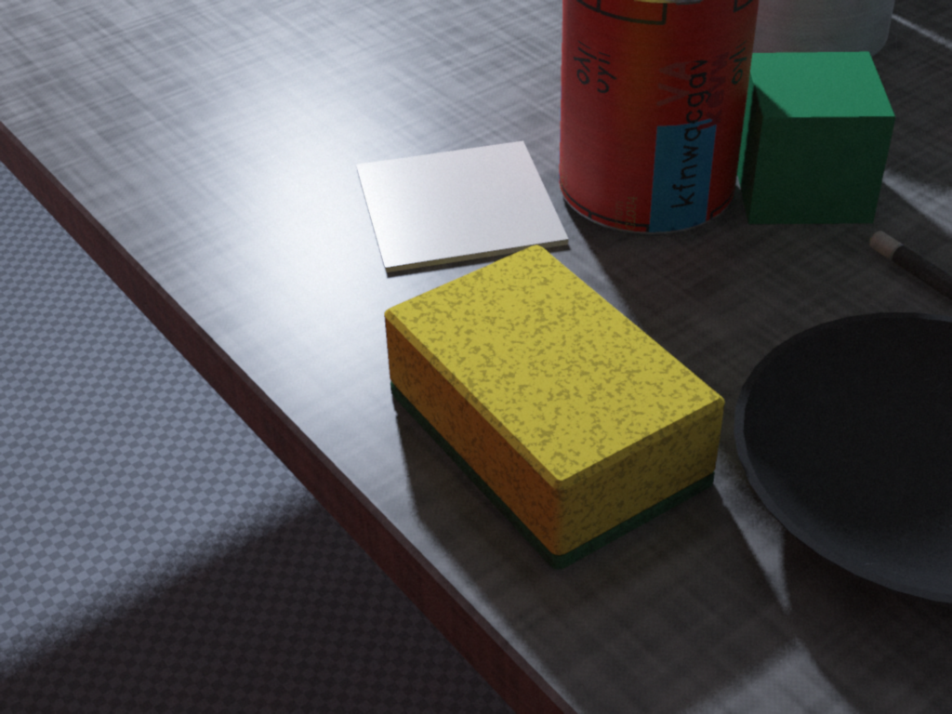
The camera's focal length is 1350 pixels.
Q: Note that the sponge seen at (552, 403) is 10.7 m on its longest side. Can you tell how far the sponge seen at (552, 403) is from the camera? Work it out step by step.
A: 10.7 m can't be right, so I'll go by the picture.
Real span ~ 10.7 cm
Endpoints: (451, 281), (664, 512)
Span in the image = sqrt((664 - 451)**2 + (512 - 281)**2) = 314 px
Depth = focal length * real span / span in the image = 1350 * 10.7 / 314 = 46.0 cm
